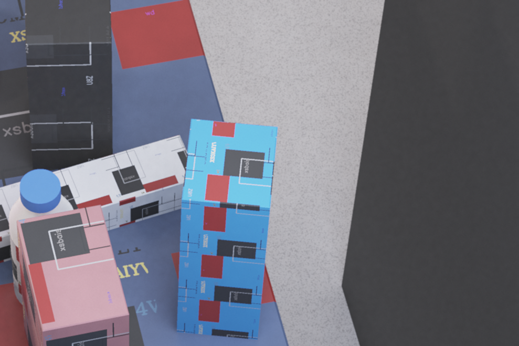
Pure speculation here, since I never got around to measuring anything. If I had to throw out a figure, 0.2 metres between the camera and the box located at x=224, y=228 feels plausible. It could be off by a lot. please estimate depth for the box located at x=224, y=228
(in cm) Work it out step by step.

Real span ~ 6.1 cm
Edges: (181, 225), (267, 233)
Span in the image = sqrt((267 - 181)**2 + (233 - 225)**2) = 86 px
Focal length ~ 2370 px
Distance from the camera = focal length * real span / span in the image = 2370 * 6.1 / 86 = 168.1 cm
